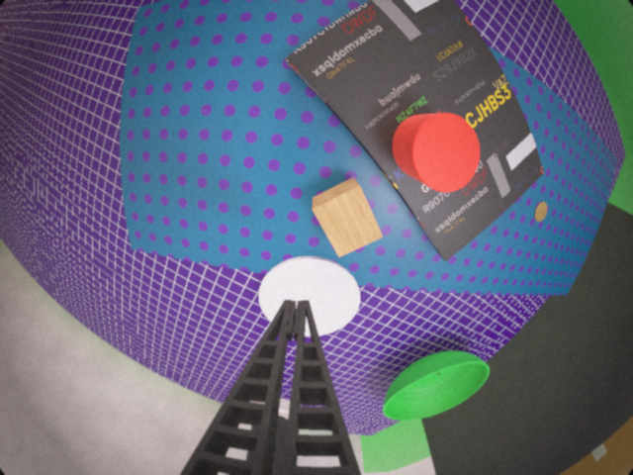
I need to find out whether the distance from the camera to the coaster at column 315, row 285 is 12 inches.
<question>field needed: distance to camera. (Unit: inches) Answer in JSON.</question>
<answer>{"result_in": 7.8}</answer>
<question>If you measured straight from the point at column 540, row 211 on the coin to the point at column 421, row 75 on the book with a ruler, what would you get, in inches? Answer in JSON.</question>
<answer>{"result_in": 7.2}</answer>
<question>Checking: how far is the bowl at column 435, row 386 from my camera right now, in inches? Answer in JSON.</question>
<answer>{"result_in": 10.8}</answer>
